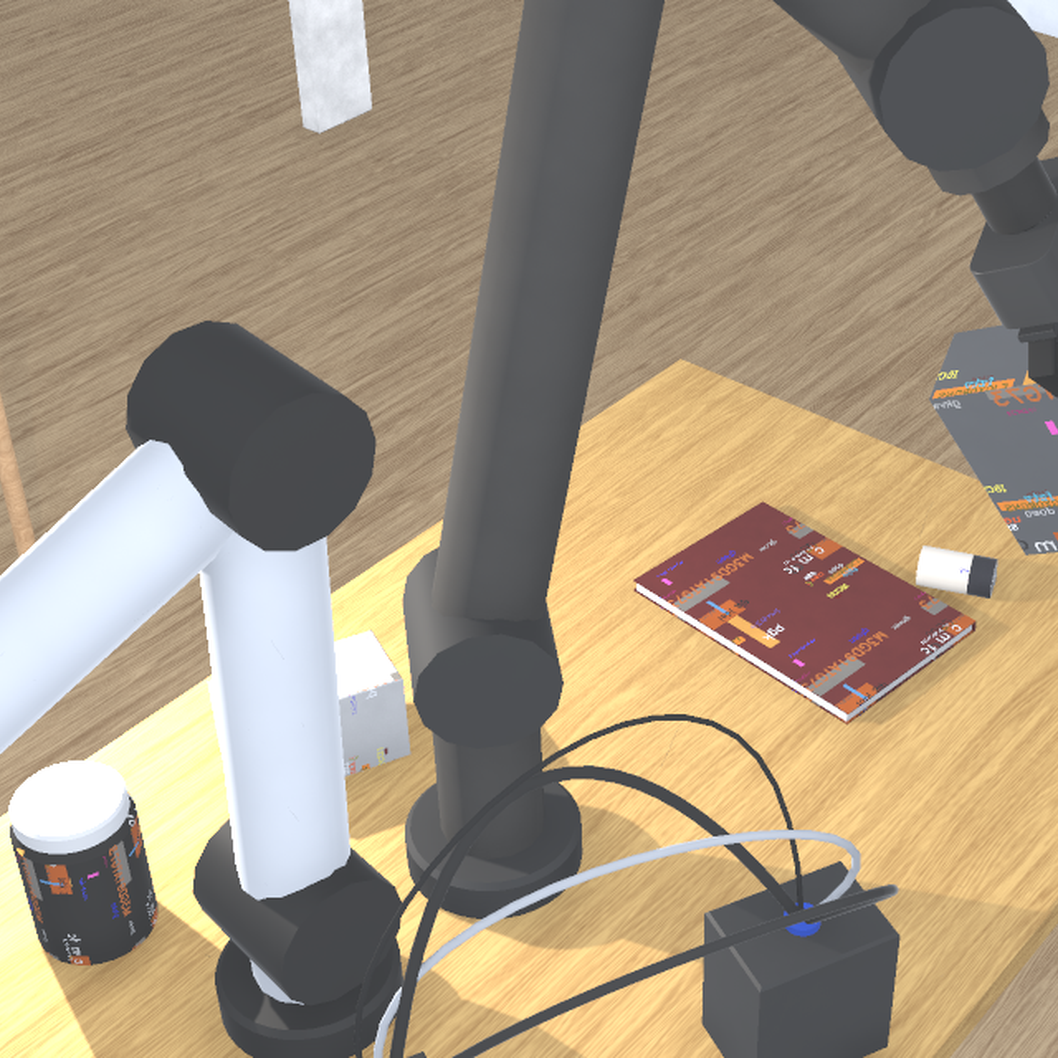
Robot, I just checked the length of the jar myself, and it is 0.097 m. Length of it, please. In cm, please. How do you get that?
Physical size = 9.7 cm (as stated)
There's nothing to calculate: the length is 9.7 cm.
